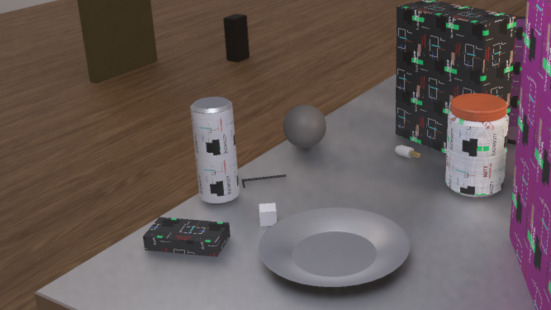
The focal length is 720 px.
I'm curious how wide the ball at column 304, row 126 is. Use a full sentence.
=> The true width of the ball at column 304, row 126 is 64mm.
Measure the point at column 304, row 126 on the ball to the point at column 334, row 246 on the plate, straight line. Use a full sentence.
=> The distance from the point at column 304, row 126 on the ball to the point at column 334, row 246 on the plate is 277mm.
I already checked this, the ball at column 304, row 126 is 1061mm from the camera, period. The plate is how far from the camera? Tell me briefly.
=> The camera sees the plate at a depth of 827mm.
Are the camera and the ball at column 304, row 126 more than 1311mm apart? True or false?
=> False.
